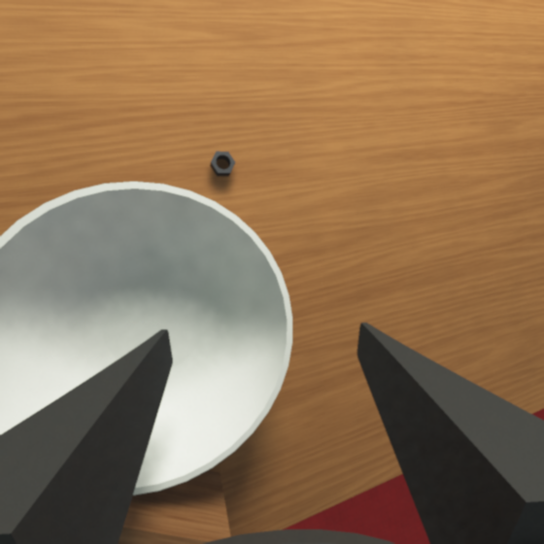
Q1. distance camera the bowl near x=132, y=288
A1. Roughly 16.5 centimetres.

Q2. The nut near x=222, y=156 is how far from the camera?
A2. Roughly 18 centimetres.

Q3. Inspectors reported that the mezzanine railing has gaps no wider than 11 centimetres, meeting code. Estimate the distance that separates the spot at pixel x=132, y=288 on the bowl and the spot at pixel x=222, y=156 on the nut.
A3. Roughly 9.3 centimetres.

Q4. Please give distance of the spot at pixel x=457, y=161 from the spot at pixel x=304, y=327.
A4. Roughly 18 centimetres.

